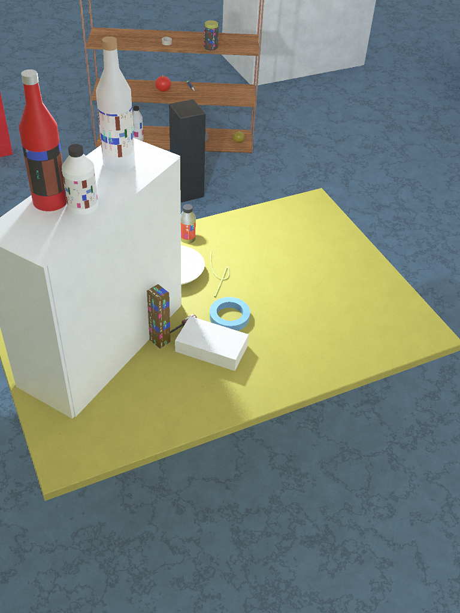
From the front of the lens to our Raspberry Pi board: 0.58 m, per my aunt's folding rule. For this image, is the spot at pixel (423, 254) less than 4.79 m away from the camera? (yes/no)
yes
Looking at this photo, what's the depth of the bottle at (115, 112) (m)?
~1.56 m
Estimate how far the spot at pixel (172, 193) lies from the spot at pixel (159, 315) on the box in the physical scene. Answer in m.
~0.32 m
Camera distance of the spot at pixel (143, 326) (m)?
~1.92 m
